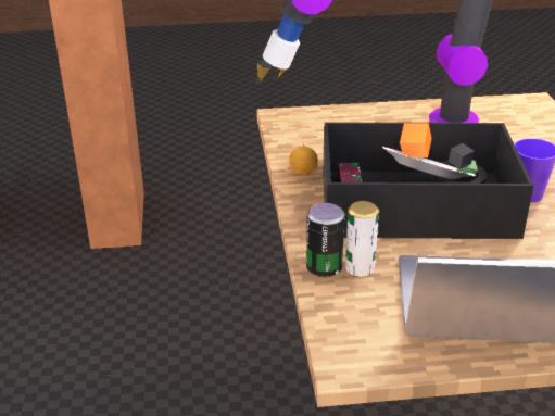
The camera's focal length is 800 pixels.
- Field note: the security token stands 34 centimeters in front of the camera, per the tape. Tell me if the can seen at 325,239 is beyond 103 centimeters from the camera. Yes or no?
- Yes.
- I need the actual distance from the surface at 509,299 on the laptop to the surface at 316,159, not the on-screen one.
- 64 centimeters.
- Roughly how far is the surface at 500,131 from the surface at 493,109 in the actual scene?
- 35 centimeters.
